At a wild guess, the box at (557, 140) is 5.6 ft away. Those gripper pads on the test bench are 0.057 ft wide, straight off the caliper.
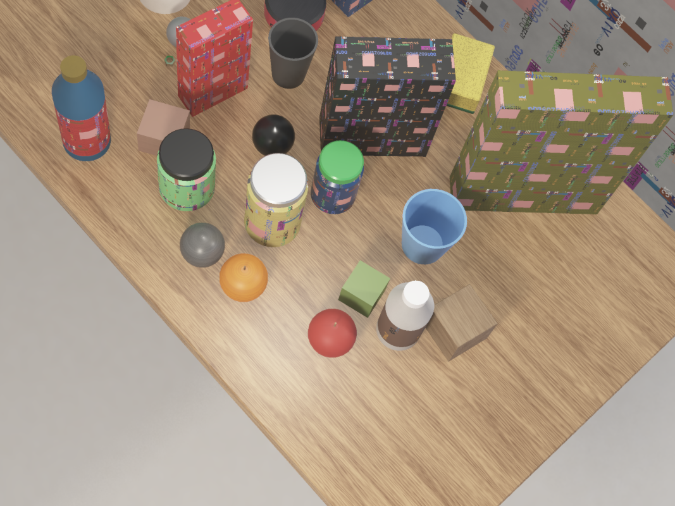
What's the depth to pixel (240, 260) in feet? The distance from the camera to pixel (240, 260) is 4.8 ft.
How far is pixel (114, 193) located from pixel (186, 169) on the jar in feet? The 3D distance between pixel (186, 169) on the jar and pixel (114, 193) comes to 0.5 ft.
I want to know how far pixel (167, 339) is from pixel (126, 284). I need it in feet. A straight line from pixel (167, 339) to pixel (126, 284) would be 0.4 ft long.
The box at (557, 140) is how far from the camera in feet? The range from the camera to the box at (557, 140) is 4.6 ft.
